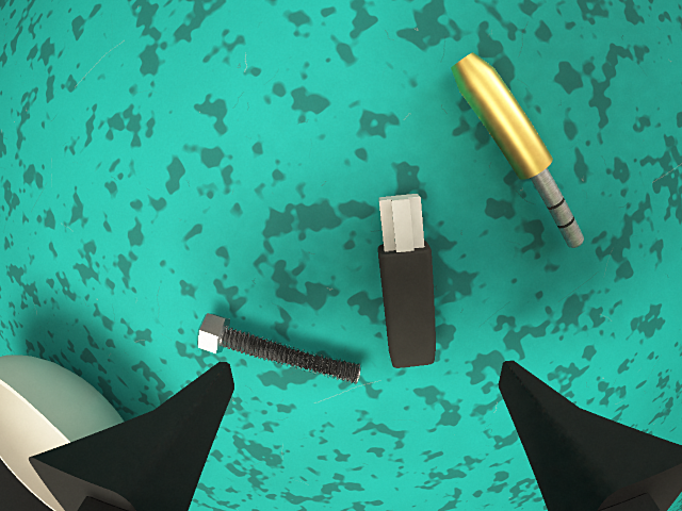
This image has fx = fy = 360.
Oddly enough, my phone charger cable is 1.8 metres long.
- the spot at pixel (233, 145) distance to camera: 0.106 metres.
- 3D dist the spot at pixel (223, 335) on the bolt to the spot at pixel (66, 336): 0.098 metres.
